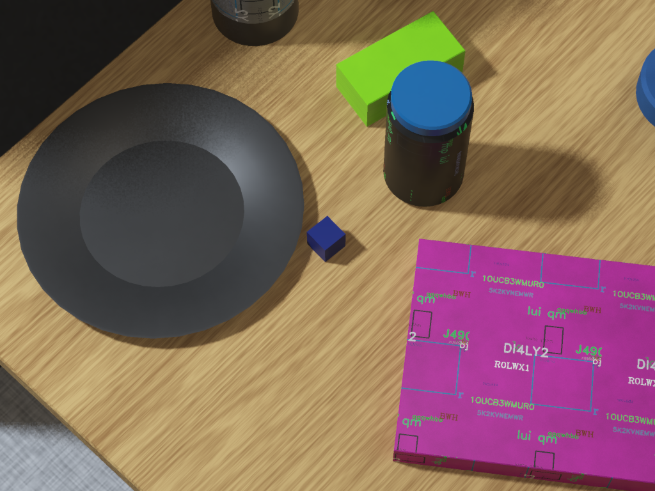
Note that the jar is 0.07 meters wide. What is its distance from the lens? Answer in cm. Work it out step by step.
Physical size ~ 7.0 cm (given)
Endpoints: (386, 131), (469, 135)
Size in the image = sqrt((469 - 386)**2 + (135 - 131)**2) = 83 px
Focal length ~ 1540 px
Distance = focal length * physical size / size in the image = 1540 * 7.0 / 83 = 129.9 cm
